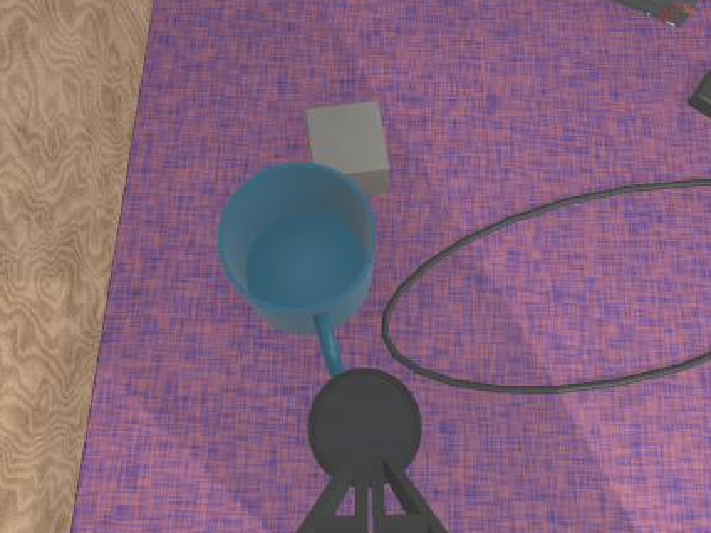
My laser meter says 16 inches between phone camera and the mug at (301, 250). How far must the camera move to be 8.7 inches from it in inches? 7.3 inches
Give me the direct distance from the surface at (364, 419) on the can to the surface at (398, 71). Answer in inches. 10.5 inches
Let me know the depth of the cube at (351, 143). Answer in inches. 14.9 inches
